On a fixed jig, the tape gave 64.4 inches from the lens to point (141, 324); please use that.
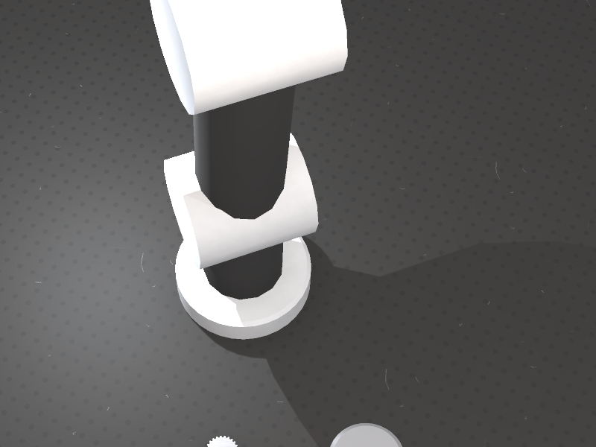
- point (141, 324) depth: 64.4 inches
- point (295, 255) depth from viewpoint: 64.6 inches
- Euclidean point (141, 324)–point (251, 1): 26.1 inches
